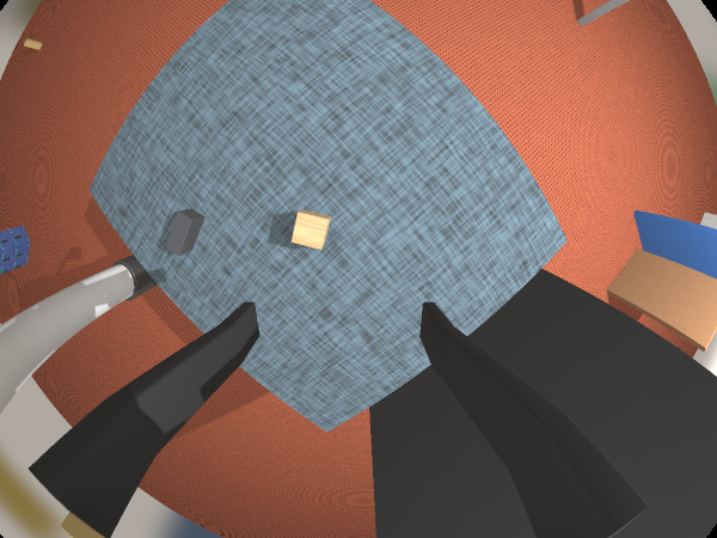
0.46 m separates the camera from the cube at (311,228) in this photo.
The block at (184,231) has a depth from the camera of 0.45 m.
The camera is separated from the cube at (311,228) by 0.46 m.
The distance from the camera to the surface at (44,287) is 1.46 m.
